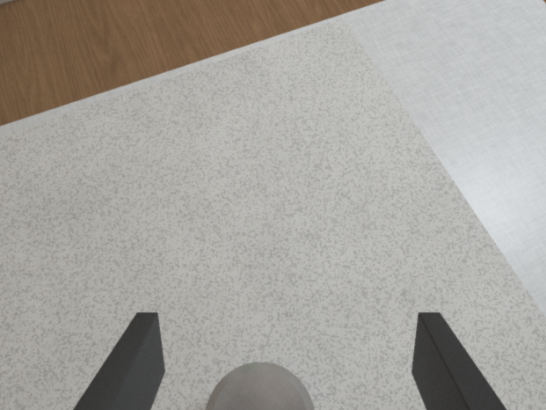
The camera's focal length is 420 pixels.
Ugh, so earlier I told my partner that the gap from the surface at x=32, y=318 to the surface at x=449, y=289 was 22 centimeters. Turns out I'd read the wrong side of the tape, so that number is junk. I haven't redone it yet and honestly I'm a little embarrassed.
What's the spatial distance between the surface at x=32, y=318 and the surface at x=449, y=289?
Roughly 34 centimeters.
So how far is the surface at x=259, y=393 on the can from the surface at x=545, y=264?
About 29 centimeters, straight-line.
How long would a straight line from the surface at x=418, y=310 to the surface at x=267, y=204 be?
approx 15 centimeters
